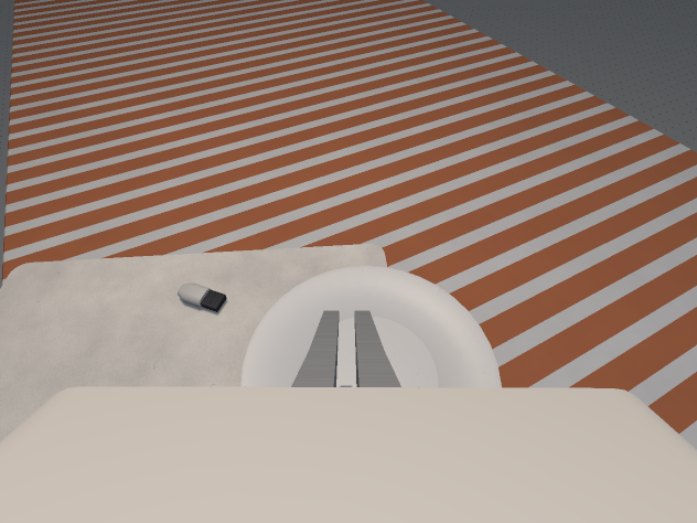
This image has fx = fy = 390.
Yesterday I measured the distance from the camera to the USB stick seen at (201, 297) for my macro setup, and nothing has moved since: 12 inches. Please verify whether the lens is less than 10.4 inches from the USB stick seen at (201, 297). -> no
